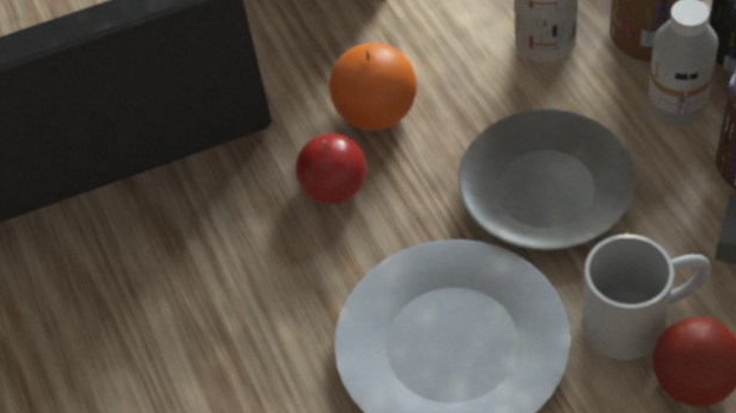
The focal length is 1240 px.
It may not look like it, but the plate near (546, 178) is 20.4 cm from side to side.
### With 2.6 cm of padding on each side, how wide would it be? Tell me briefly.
Going by the figure you gave, it's 25.6 cm.

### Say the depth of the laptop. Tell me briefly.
138.8 cm.

